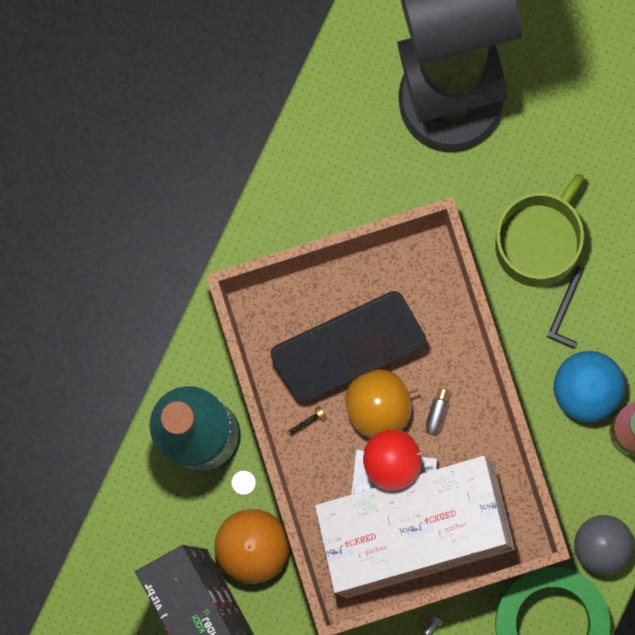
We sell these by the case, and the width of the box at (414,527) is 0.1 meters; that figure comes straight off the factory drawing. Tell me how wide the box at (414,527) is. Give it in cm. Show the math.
Physical size ≈ 10.0 cm, as given
So the width is 10.0 cm.
